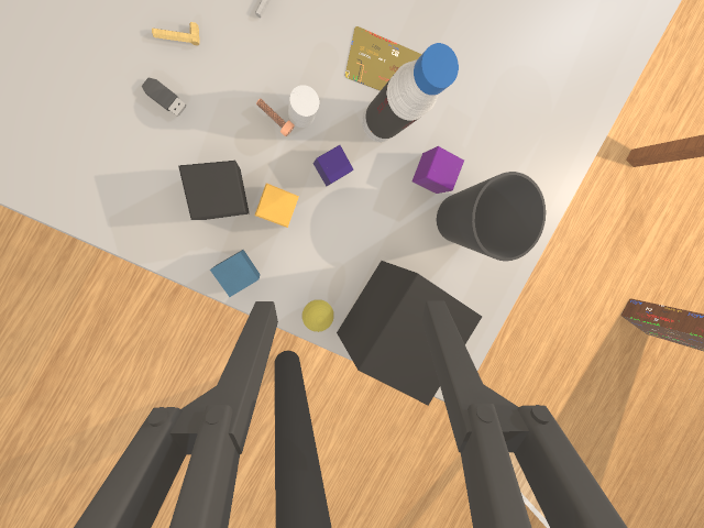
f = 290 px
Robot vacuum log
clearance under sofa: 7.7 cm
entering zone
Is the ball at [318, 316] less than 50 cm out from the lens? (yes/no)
yes
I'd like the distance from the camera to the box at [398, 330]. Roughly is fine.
About 27 cm.
